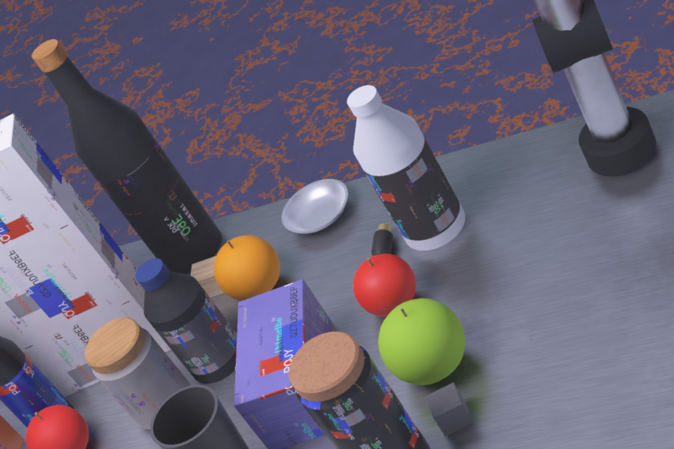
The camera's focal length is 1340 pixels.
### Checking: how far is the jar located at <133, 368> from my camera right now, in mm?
1274 mm or so.

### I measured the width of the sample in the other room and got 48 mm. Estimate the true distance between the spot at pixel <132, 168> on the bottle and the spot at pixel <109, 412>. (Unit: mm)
It comes to 254 mm.

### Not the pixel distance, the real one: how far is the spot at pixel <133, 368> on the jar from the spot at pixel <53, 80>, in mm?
It's about 304 mm.

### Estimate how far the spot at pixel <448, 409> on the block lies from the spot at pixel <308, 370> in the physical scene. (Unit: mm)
They're about 148 mm apart.

